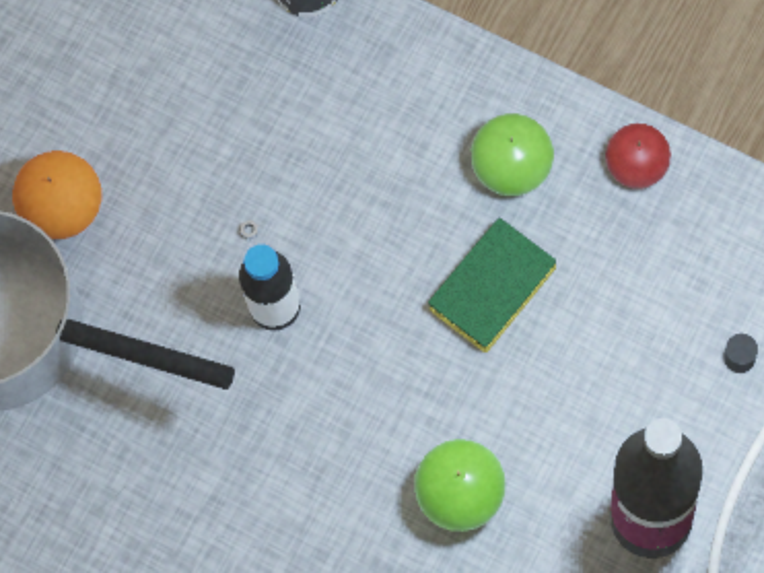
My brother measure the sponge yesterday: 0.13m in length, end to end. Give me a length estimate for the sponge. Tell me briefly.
It's 0.13m.
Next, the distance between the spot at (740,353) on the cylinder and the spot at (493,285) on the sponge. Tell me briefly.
0.28m
